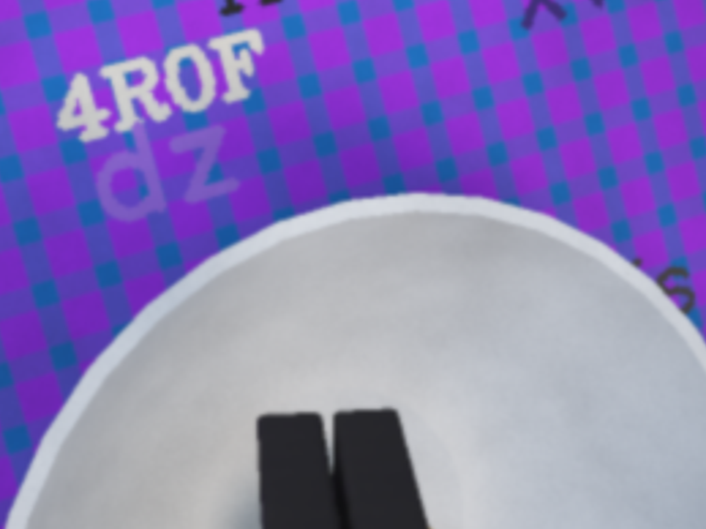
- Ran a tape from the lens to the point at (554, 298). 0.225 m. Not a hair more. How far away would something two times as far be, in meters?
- 0.45 m
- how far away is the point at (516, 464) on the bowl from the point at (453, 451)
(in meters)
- 0.017 m
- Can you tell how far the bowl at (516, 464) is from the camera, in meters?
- 0.256 m
